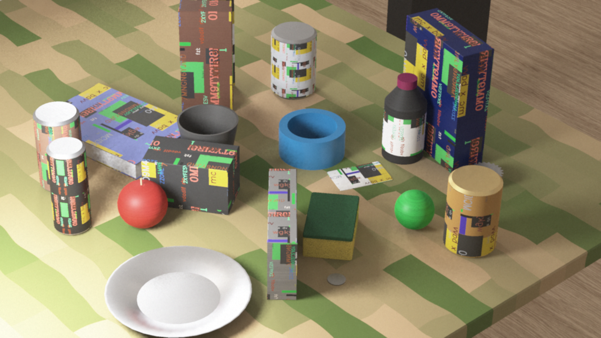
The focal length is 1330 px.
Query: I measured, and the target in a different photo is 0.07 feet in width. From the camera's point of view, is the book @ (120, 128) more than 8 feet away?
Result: no
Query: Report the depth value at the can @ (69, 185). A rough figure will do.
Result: 6 feet
